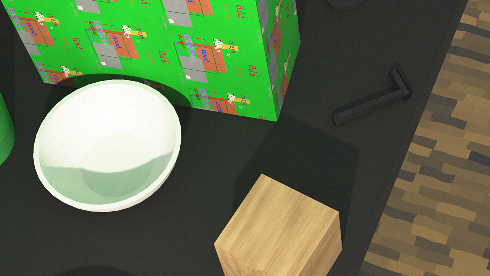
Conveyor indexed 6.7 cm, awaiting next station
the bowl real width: 8 cm.
